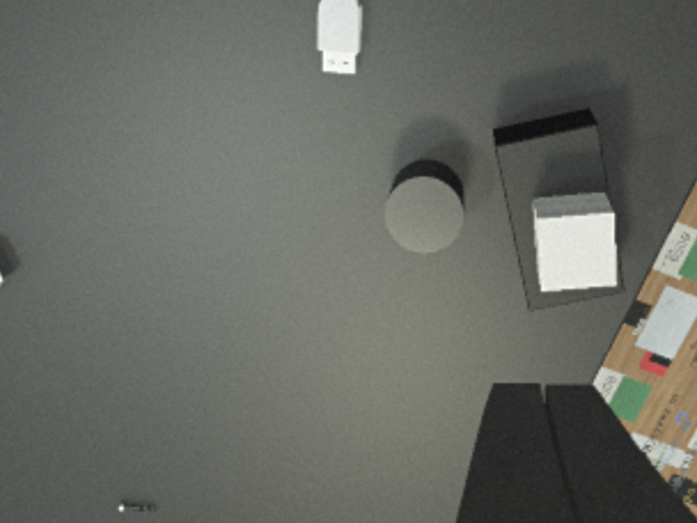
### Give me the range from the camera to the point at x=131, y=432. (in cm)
52.4

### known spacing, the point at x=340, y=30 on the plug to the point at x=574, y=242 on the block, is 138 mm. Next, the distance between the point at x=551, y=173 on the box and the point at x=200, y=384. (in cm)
21.6

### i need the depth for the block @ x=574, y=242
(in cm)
38.8

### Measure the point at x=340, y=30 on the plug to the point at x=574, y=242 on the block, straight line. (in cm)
13.8

